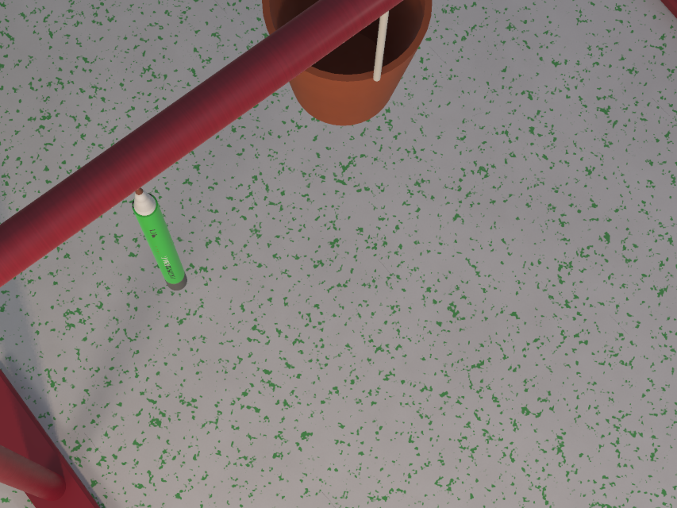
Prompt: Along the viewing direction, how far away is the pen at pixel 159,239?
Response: approximately 20 inches

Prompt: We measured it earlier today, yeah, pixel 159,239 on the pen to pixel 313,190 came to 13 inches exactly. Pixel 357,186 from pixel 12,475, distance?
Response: approximately 11 inches

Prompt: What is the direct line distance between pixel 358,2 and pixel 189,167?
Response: approximately 16 inches

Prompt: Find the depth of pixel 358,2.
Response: approximately 17 inches

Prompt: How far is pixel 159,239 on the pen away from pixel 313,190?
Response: 13 inches

